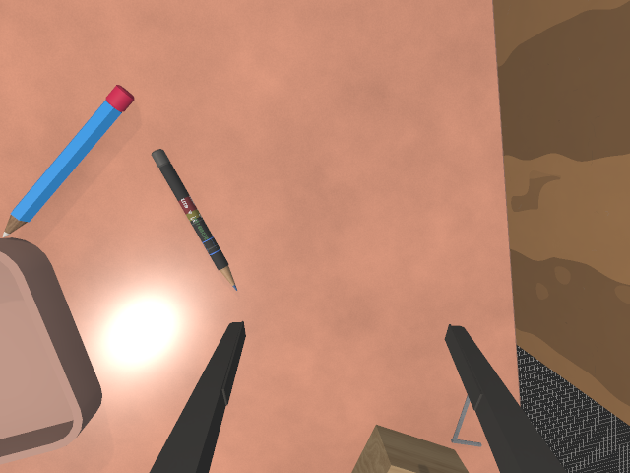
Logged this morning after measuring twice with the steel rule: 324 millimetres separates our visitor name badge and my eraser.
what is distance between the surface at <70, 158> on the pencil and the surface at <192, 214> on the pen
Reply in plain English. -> Straight-line distance, the surface at <70, 158> on the pencil to the surface at <192, 214> on the pen: 71 millimetres.
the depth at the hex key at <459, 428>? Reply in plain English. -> The distance from the camera to the hex key at <459, 428> is 244 millimetres.
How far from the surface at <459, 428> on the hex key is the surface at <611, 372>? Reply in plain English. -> A string stretched from the surface at <459, 428> on the hex key to the surface at <611, 372> would measure 464 millimetres.
